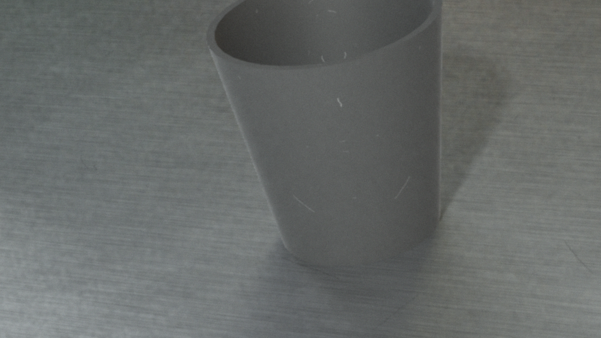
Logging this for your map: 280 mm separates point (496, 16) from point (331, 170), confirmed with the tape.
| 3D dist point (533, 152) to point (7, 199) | 267 mm |
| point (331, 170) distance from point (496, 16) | 280 mm |
